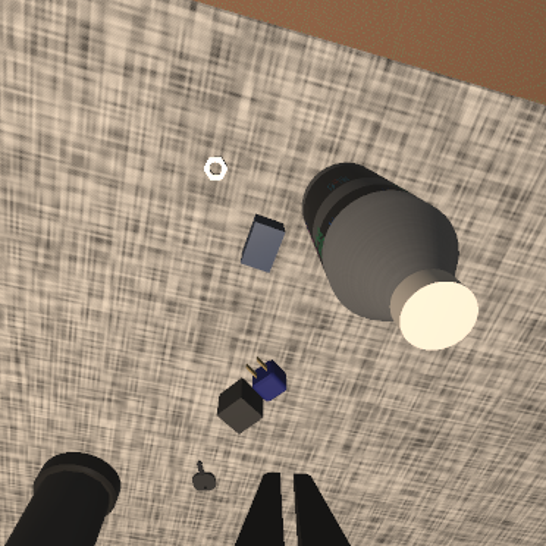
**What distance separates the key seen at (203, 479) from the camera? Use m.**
0.448

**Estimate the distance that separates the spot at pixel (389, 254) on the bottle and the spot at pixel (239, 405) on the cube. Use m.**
0.247

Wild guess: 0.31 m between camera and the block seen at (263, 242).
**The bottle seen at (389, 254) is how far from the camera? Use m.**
0.186

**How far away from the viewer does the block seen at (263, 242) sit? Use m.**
0.326

